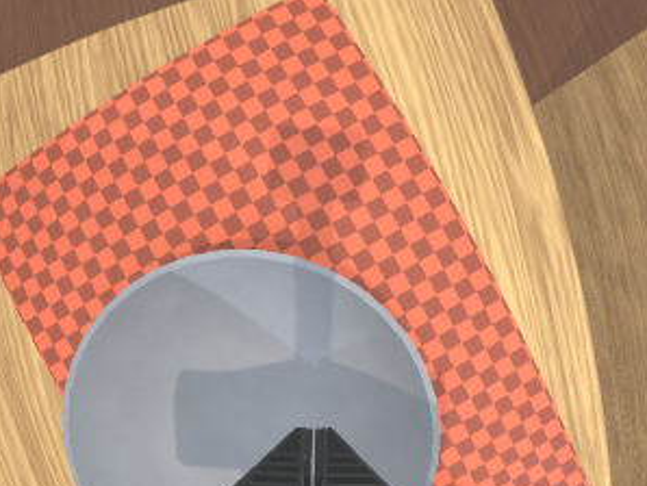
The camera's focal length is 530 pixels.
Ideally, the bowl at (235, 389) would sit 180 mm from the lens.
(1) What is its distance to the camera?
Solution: 241 mm
